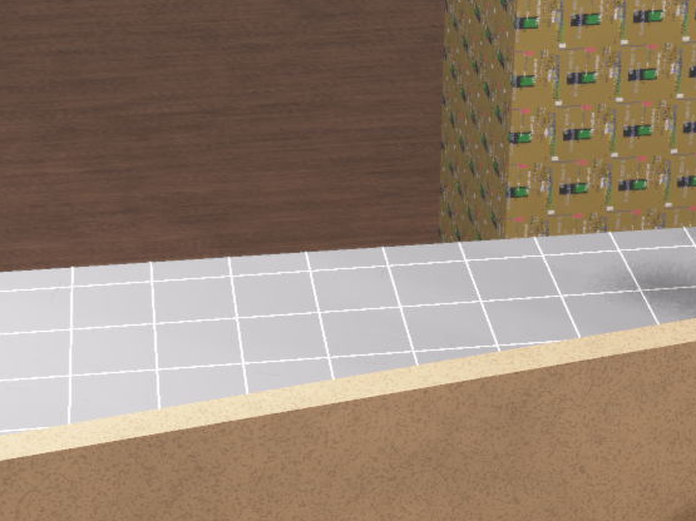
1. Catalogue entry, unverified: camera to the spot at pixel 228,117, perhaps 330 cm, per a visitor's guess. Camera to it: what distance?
approximately 295.2 cm
